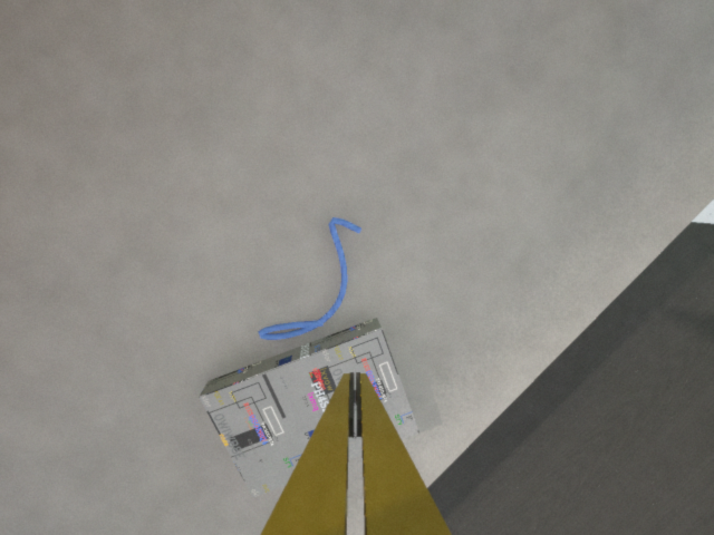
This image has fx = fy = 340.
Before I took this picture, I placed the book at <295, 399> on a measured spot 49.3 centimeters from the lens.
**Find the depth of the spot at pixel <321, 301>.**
50.9 centimeters.

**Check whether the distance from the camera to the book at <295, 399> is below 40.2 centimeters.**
No.

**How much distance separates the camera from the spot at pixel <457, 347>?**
55.2 centimeters.

